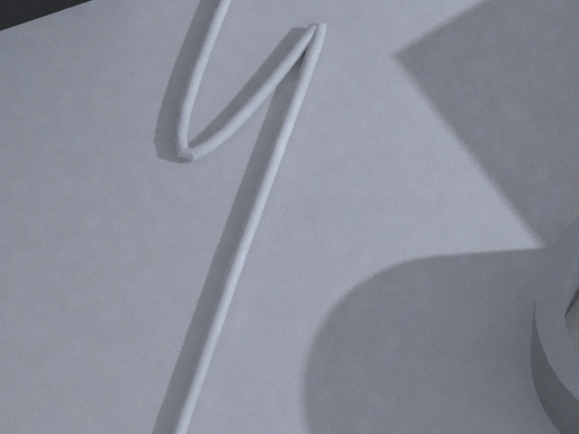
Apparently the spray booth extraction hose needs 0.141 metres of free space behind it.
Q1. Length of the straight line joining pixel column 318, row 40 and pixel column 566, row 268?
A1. 0.159 metres

